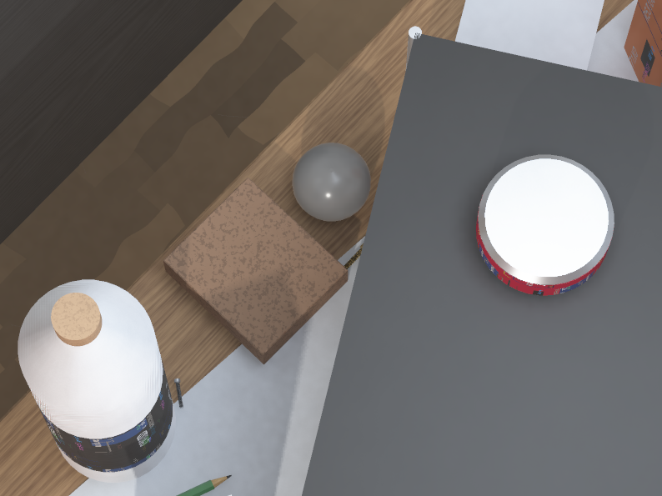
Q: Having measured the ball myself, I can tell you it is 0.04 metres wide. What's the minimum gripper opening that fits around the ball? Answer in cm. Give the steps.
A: Actual size = 4.0 cm (your figure)
So the width is 4.0 cm.
